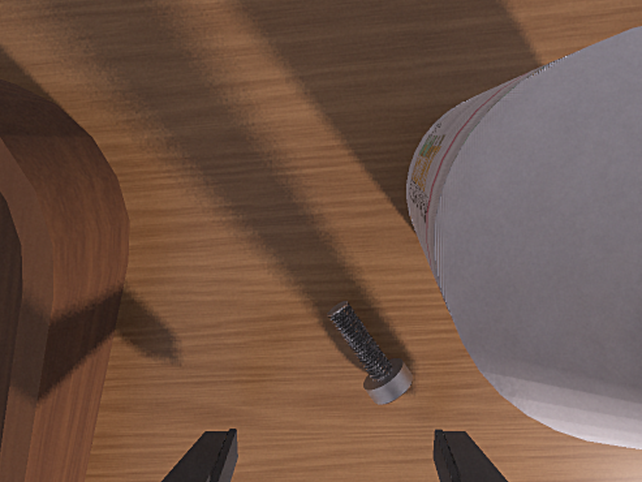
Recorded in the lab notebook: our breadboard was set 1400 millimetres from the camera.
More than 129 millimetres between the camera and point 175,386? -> yes
